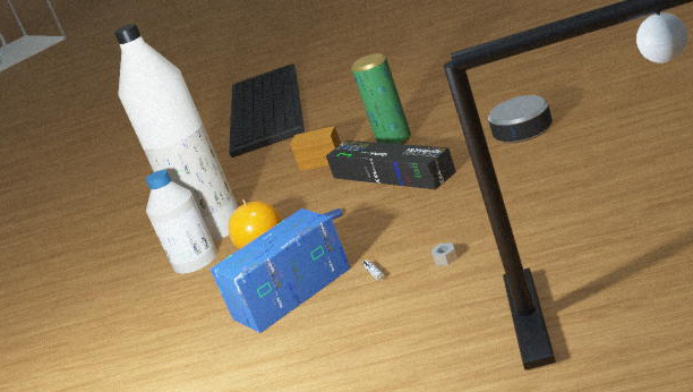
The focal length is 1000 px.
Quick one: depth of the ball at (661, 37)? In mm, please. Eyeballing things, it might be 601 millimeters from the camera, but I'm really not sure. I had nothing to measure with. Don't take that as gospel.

849 millimeters

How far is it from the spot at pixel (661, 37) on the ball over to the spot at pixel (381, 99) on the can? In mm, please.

645 millimeters

